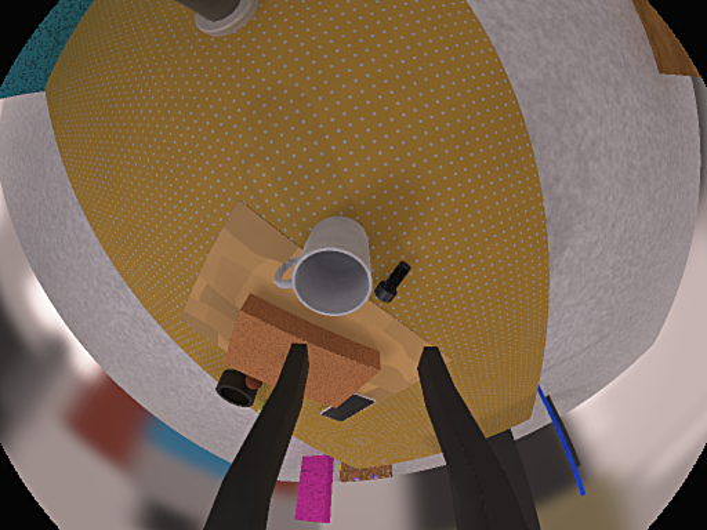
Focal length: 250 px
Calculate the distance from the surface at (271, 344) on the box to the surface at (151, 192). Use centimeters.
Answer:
33.2 cm
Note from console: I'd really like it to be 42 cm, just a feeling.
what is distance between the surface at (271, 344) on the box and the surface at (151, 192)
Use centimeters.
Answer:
33.2 cm
